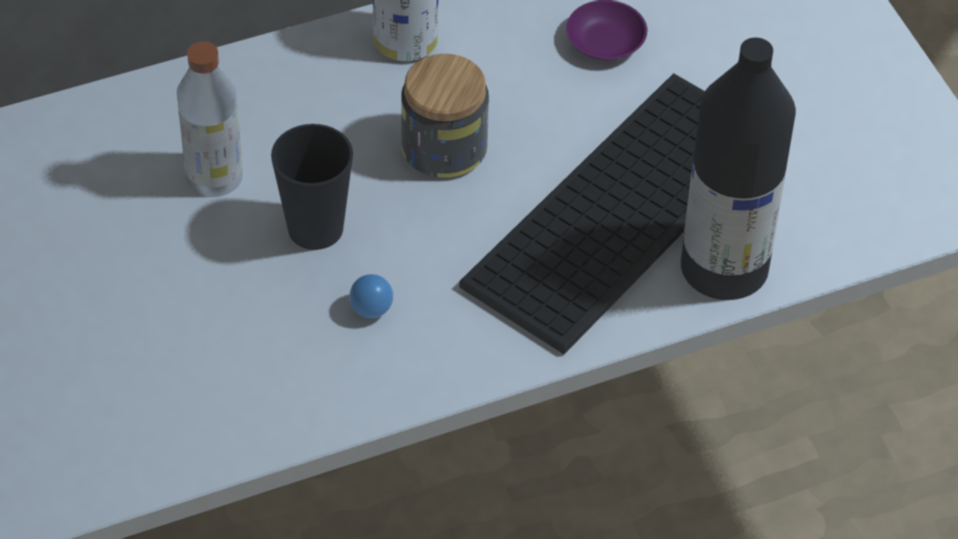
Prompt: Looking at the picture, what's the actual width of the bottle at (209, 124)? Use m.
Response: I'd estimate 0.06 m.

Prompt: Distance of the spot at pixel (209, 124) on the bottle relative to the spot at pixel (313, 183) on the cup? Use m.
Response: Around 0.12 m.

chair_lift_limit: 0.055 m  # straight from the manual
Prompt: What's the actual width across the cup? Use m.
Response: Around 0.07 m, I'd say.

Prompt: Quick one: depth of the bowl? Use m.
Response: 2.77 m, roughly.

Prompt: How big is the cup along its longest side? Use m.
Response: 0.12 m, roughly.

